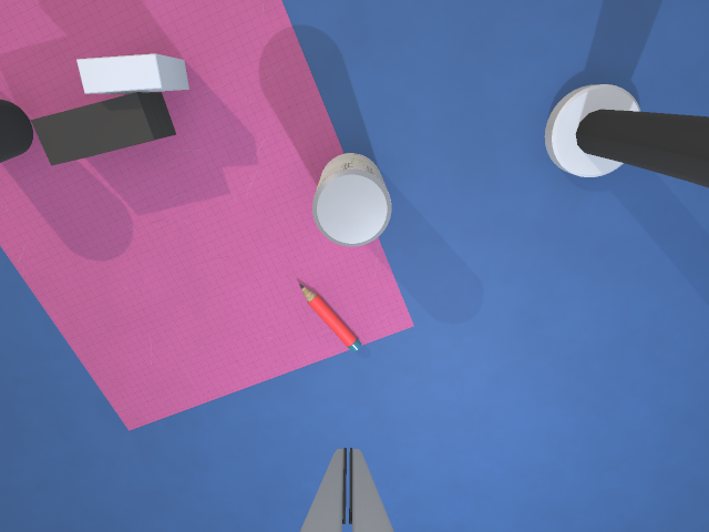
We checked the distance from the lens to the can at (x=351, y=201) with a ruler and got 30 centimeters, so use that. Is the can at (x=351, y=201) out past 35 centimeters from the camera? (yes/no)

No

